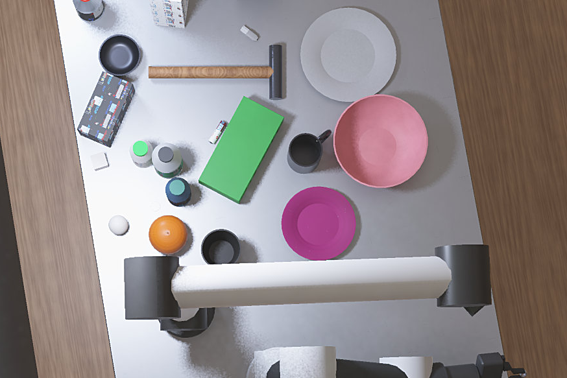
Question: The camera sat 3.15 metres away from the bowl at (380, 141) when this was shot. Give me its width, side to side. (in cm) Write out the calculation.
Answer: Distance from the camera = 315.0 cm (your figure)
Endpoints: (333, 141), (427, 141)
Size in pixels = 427 − 333 = 94 px
Focal length ≈ 1560 px
Real size = distance from the camera × size in pixels / focal length = 315.0 × 94 / 1560 = 19.0 cm
